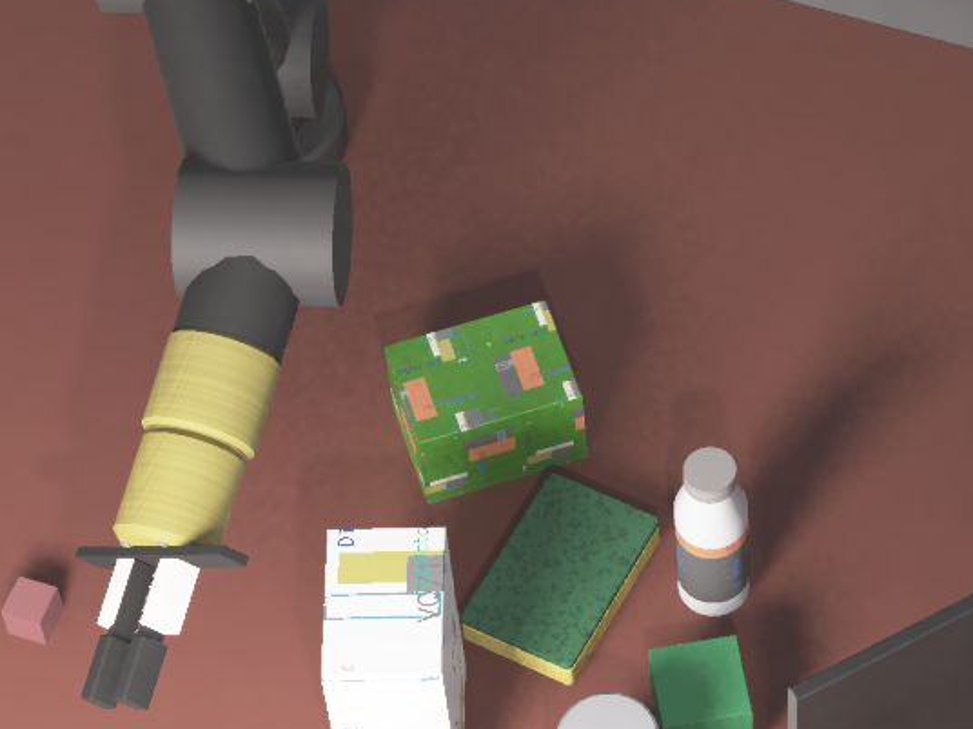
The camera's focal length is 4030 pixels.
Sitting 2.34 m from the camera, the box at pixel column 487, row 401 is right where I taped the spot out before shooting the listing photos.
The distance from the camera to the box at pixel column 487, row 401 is 2.34 m.
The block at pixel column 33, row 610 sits 2.31 m from the camera.
